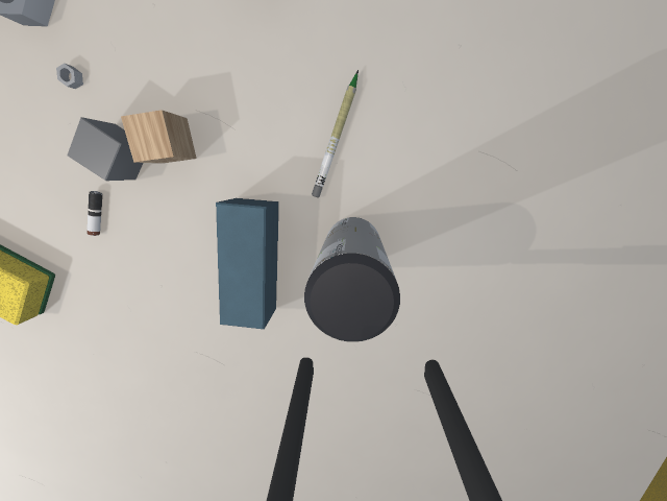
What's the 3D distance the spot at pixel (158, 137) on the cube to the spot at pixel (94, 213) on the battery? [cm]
12 cm
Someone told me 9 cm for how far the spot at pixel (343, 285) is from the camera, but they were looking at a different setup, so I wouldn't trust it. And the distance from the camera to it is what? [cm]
Its depth is about 15 cm.
